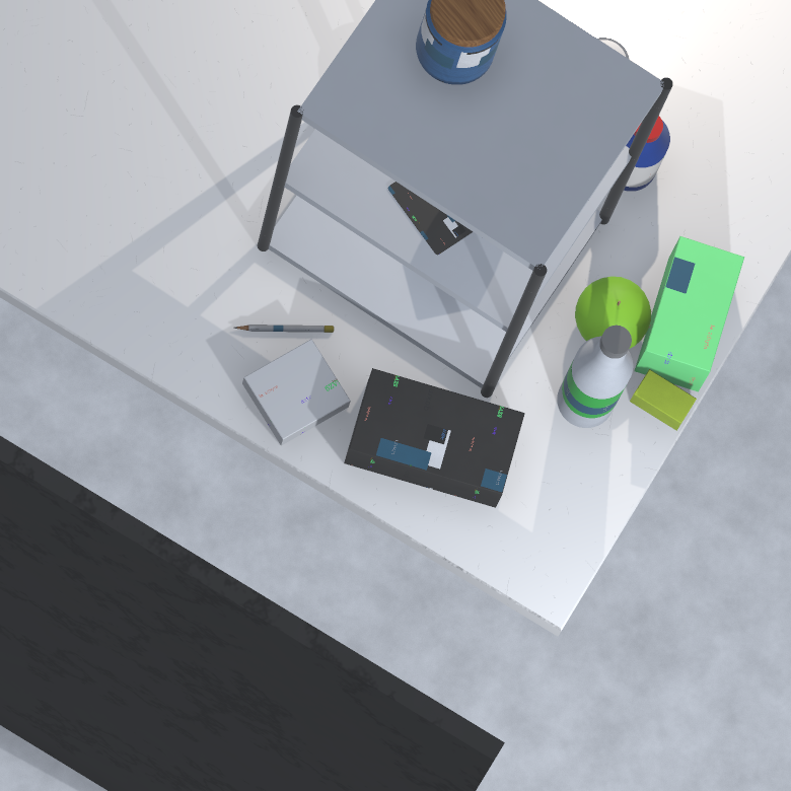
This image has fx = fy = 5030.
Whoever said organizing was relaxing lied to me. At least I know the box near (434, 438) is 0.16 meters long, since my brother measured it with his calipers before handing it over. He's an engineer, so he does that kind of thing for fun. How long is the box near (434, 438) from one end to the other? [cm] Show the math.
Actual size = 16.0 cm (as stated)
Answer: 16.0 cm
